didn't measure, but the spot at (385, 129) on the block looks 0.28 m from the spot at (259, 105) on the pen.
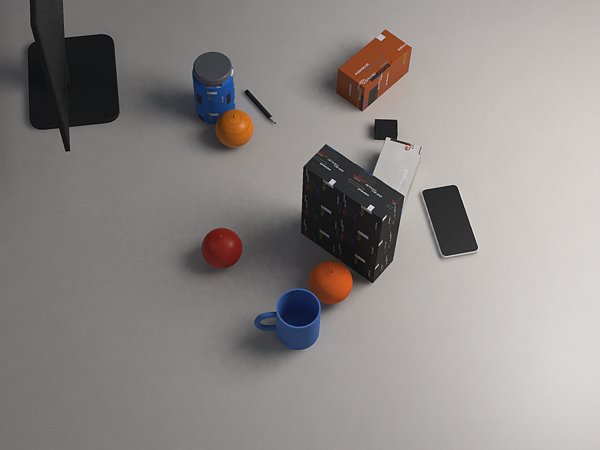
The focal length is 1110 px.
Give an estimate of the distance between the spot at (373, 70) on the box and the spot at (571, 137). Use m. approx. 0.4 m
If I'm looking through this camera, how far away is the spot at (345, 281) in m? approx. 1.87 m
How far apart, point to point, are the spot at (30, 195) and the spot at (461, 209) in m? approx. 0.79 m
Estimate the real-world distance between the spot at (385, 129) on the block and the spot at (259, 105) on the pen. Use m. approx. 0.25 m
